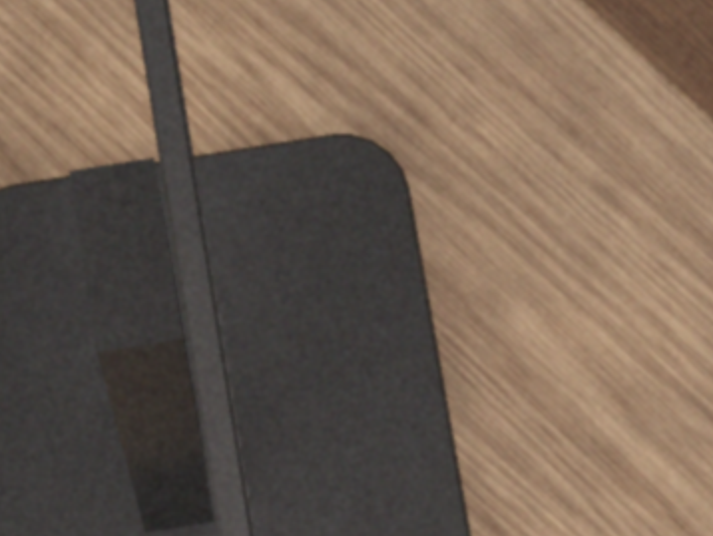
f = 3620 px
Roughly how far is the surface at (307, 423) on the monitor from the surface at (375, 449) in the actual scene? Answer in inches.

1

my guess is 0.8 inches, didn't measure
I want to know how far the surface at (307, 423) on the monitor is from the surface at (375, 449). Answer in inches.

1

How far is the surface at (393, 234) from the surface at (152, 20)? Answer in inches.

18.1

